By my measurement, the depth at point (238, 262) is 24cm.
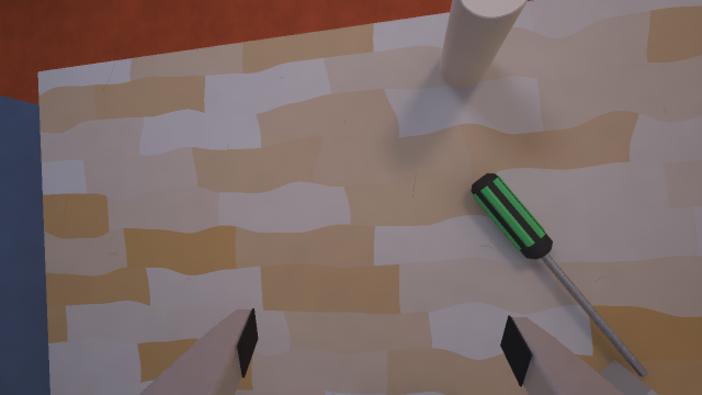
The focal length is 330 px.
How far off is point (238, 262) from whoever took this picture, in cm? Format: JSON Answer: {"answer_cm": 24}
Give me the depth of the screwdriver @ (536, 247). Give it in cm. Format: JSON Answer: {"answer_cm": 18.7}
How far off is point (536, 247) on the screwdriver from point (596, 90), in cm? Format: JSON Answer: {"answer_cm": 10.1}
